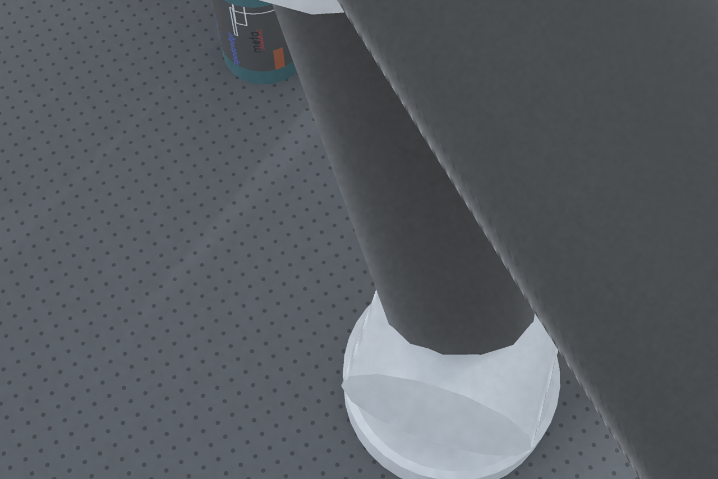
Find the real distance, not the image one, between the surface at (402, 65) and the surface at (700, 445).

0.078 m

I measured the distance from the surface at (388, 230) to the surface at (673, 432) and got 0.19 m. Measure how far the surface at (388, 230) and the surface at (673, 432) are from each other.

0.19 m

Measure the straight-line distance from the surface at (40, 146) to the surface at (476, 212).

0.526 m

